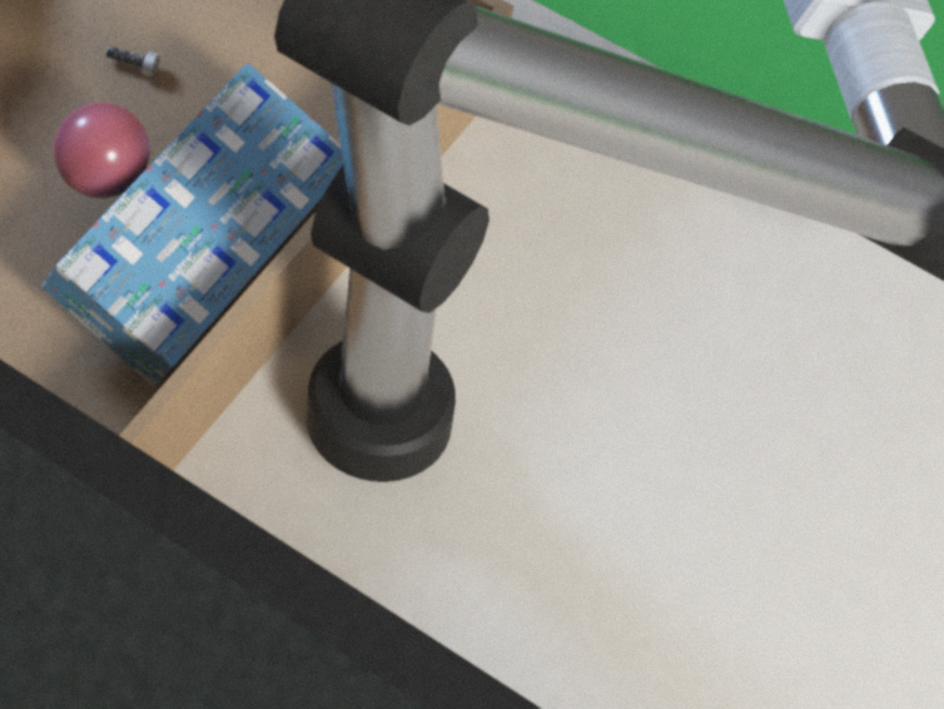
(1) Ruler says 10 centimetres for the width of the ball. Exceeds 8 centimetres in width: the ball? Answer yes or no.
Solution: Yes.
